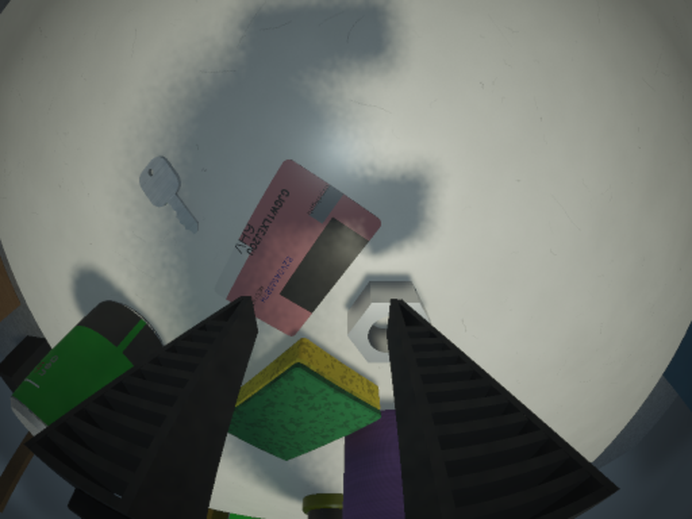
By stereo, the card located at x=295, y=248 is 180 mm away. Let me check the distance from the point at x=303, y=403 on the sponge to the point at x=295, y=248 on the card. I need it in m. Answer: ~0.117 m
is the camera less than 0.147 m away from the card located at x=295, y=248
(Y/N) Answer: N
